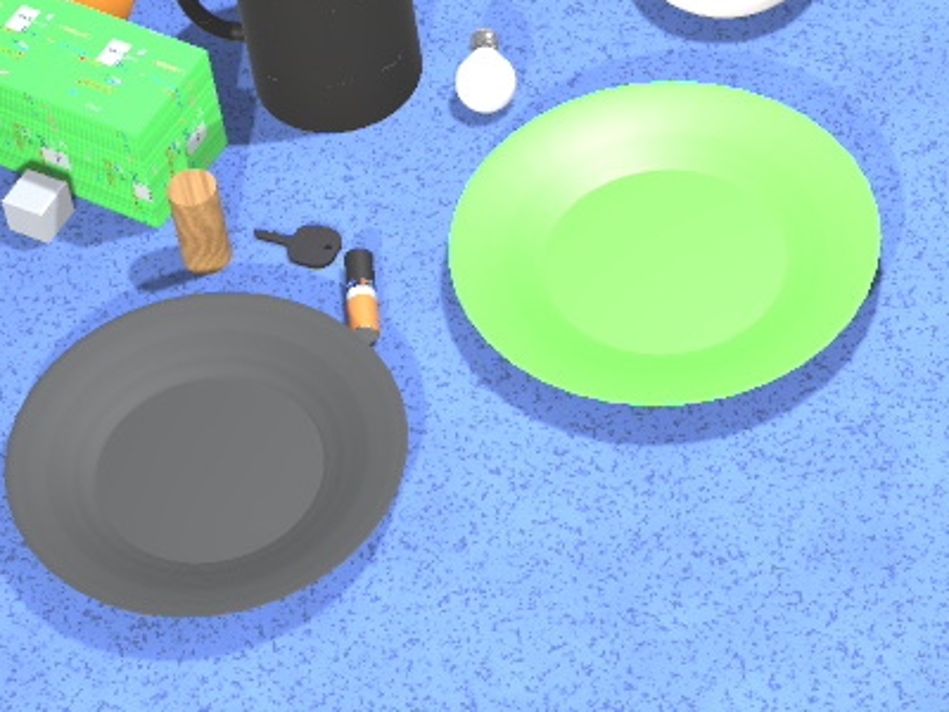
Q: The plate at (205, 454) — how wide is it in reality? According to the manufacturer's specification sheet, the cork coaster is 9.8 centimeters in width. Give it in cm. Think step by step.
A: Distance from the camera: about 177.1 cm
Endpoints: (5, 454), (406, 454)
Apparent size = 406 - 5 = 401 px
Focal length: about 3780 px
True size = distance from the camera * apparent size / focal length = 177.1 * 401 / 3780 = 18.8 cm
